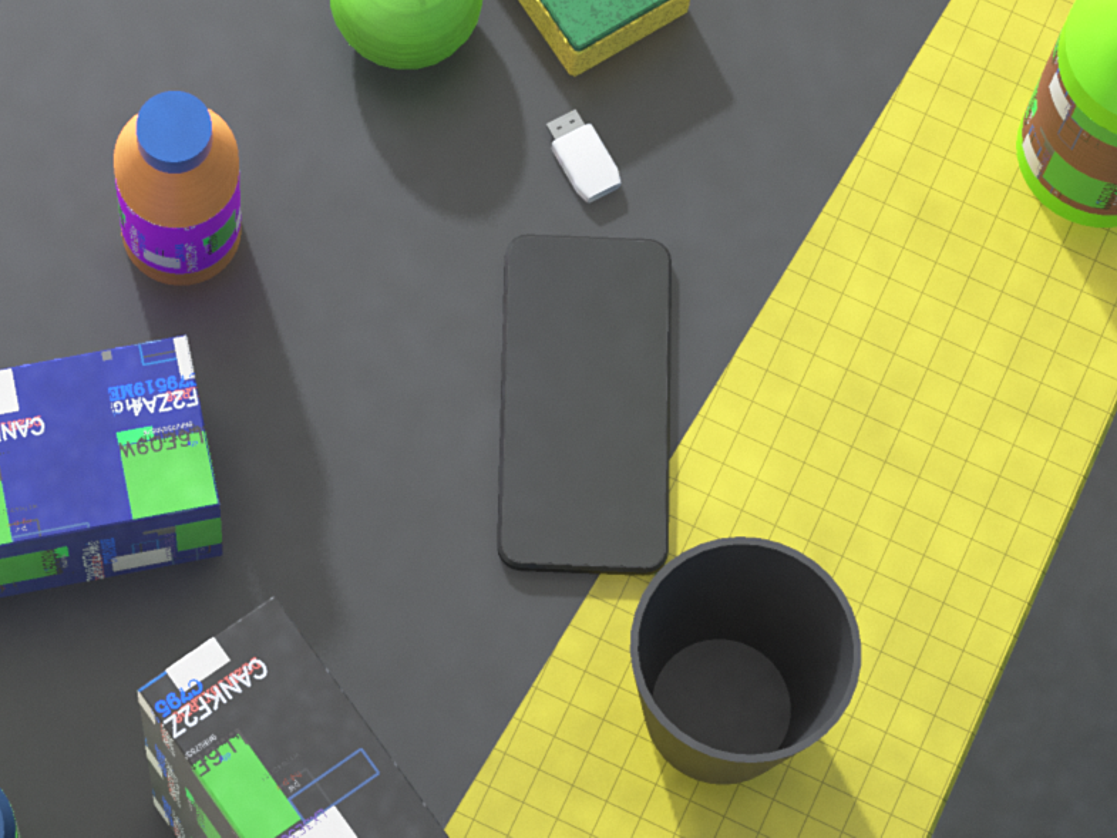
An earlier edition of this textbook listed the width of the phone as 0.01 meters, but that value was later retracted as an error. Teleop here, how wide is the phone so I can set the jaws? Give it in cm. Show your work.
Depth ≈ 169.4 cm
Edge pixels: (502, 403), (669, 407)
Apparent span = √((669 − 502)² + (407 − 403)²) = 167 px
Focal length ≈ 4130 px
Actual span = depth × apparent span / focal length = 169.4 × 167 / 4130 = 6.8 cm
